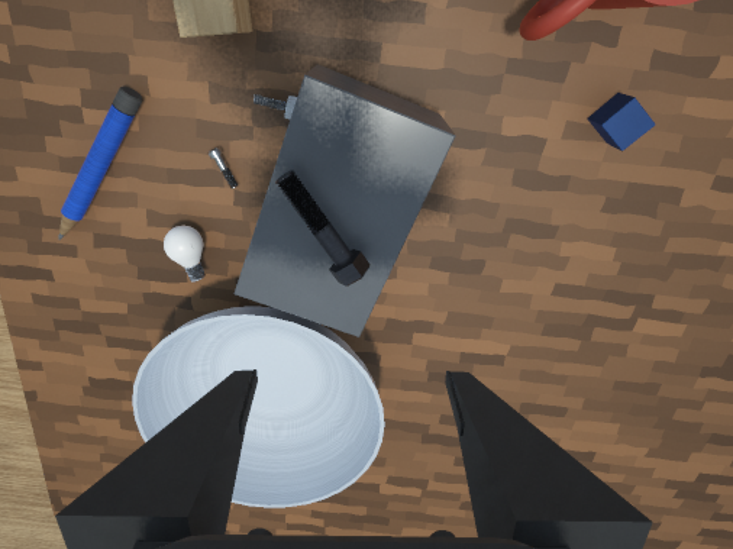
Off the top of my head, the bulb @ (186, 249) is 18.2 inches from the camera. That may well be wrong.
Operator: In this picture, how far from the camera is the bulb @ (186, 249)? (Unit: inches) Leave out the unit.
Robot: 13
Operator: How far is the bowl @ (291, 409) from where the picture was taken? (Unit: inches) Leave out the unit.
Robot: 16.6
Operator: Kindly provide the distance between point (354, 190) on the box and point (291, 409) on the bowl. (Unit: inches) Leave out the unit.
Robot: 9.1
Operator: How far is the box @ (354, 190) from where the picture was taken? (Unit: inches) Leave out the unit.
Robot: 10.5
